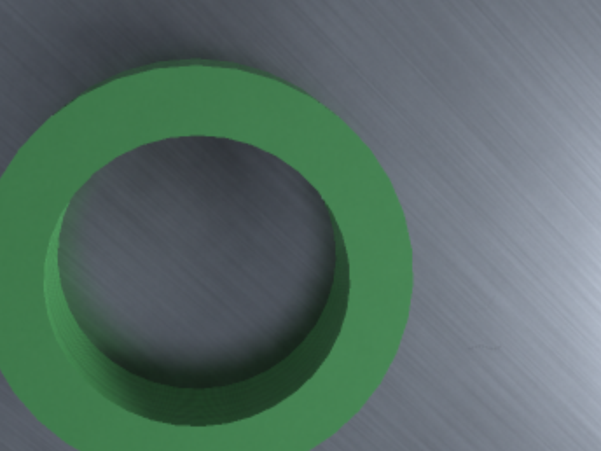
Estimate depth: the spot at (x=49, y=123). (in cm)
Estimated at 21.4 centimetres.
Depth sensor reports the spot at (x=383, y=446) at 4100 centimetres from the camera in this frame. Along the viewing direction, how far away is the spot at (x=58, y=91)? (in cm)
The spot at (x=58, y=91) sits about 23.6 centimetres away.
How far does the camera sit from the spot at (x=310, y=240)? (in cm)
That's 25.3 centimetres.
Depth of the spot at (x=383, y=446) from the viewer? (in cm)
Roughly 27.1 centimetres. The 4100 centimetres figure must have the wrong number or unit.
